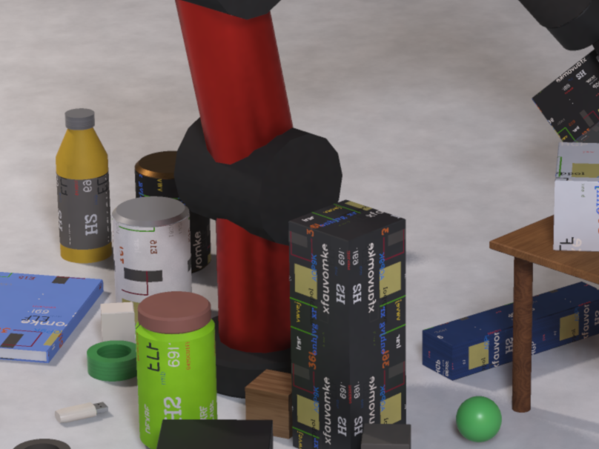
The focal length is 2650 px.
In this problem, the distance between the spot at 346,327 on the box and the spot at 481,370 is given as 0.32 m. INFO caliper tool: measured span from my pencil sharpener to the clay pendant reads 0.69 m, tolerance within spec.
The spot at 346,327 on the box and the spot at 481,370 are 0.32 m apart.
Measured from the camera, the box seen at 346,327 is 2.64 m away.
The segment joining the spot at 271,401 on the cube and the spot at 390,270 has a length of 0.21 m.
